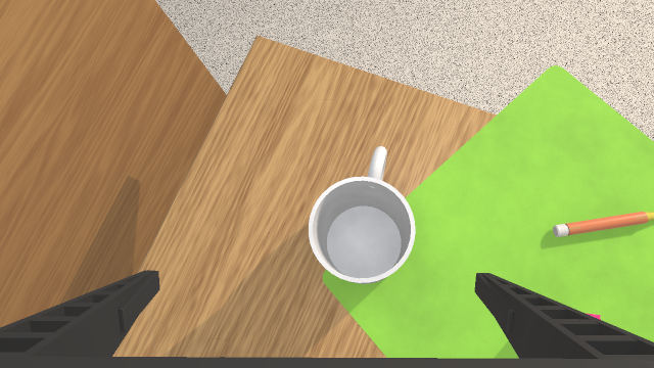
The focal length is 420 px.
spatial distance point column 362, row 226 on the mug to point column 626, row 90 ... 133 centimeters
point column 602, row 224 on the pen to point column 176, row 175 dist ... 58 centimeters
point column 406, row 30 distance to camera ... 142.8 centimeters
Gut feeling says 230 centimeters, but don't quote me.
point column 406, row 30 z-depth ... 142.8 centimeters
